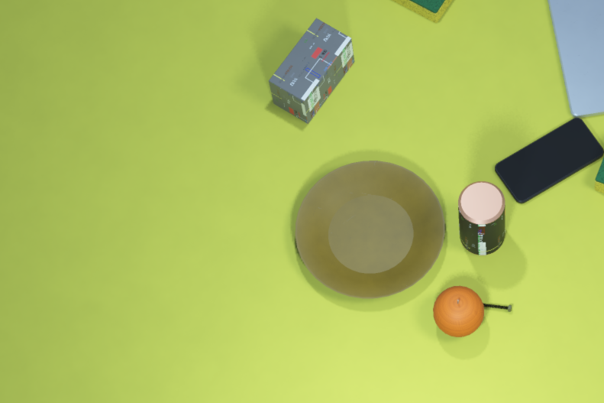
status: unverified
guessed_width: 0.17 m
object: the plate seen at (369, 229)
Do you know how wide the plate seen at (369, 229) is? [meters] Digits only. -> 0.21
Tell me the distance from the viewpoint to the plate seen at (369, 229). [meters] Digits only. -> 3.04
